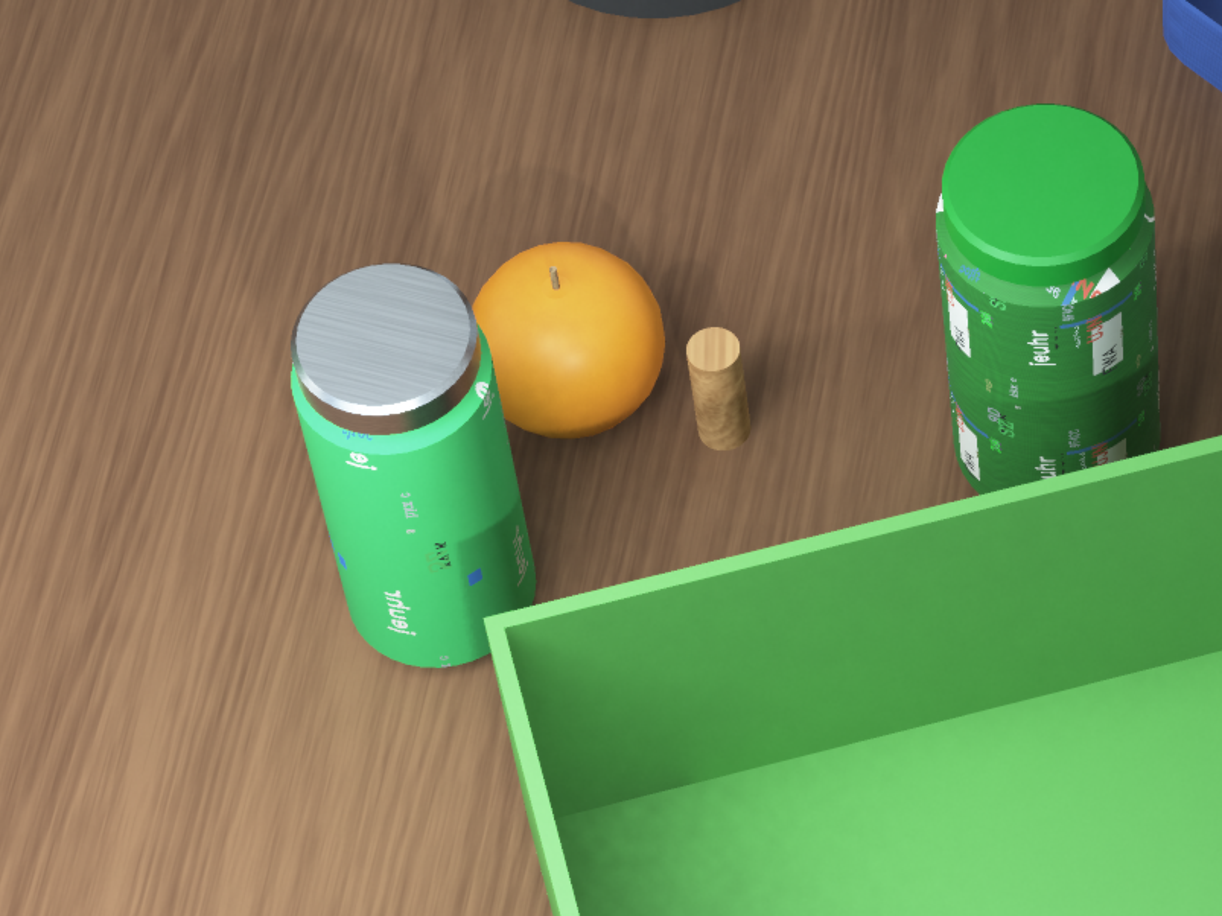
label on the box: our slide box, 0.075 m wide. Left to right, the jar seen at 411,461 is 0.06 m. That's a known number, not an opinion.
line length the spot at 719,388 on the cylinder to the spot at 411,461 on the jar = 0.15 m
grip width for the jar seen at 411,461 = 0.06 m
